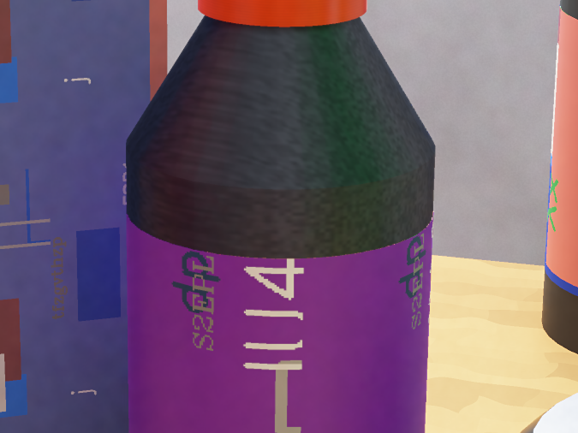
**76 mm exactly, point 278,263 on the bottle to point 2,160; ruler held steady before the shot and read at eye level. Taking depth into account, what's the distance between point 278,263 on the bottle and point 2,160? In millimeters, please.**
76 mm.

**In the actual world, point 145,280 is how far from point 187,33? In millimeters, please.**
597 mm.

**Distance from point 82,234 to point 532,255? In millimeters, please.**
555 mm.

